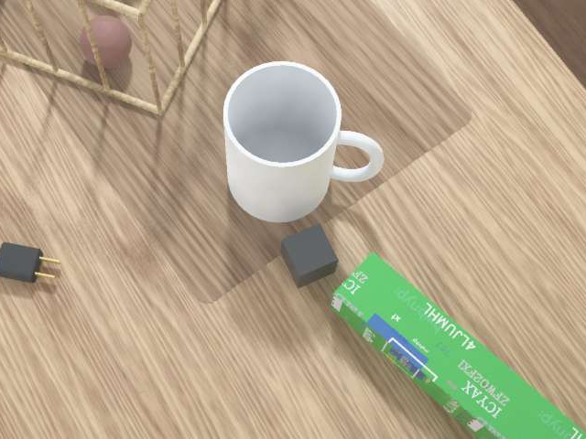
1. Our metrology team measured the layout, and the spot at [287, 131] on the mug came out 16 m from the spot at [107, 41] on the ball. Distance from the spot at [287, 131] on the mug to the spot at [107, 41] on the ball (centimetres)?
That 16 m doesn't fit this picture. I'd estimate 16.2 centimeters.
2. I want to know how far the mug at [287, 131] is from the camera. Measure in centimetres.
75.4 centimeters
